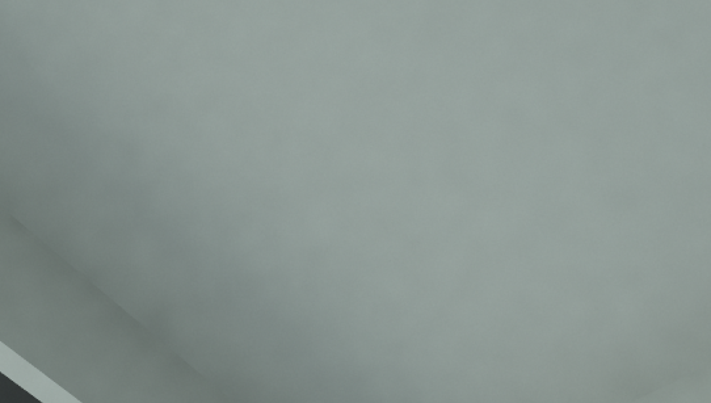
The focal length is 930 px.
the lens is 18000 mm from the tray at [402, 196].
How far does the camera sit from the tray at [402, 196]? I think there's been a mix-up: it looks like 222 mm, not 18000 mm.
